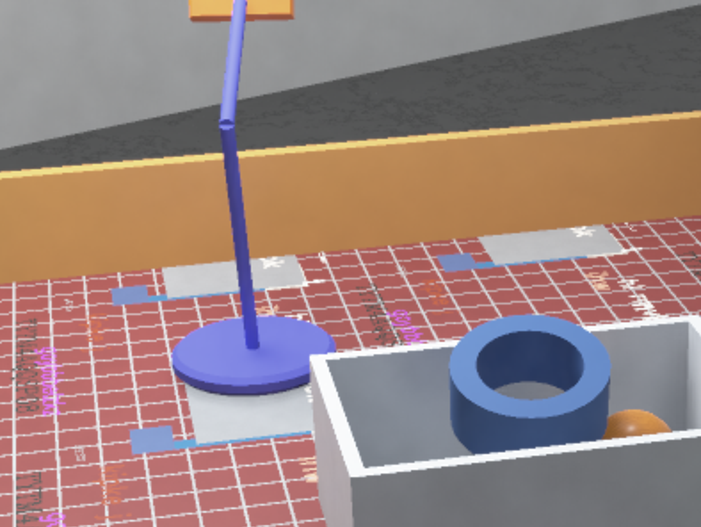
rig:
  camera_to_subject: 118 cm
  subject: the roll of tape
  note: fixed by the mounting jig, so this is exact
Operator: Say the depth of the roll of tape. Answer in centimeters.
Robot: Based on your figure, 118 cm.
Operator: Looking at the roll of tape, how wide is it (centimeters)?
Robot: 9 cm
